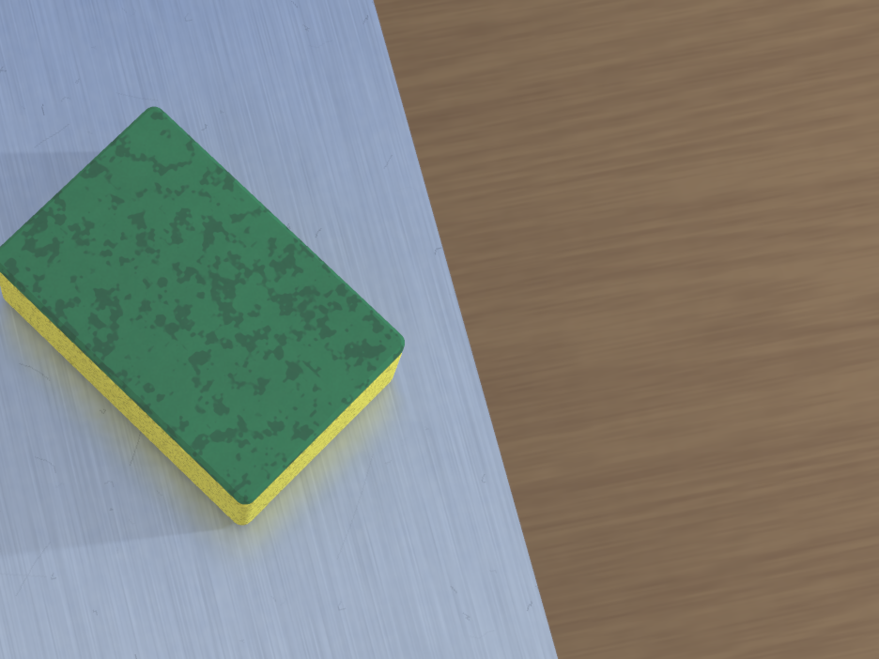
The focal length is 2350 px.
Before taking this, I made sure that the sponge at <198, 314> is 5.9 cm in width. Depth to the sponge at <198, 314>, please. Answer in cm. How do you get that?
Actual size ≈ 5.9 cm (your figure)
Edge pixels: (110, 401), (282, 223)
Size in the image = √((282 - 110)² + (401 - 223)²) = 248 px
Depth = focal length · actual size / size in the image = 2350 · 5.9 / 248 = 55.9 cm
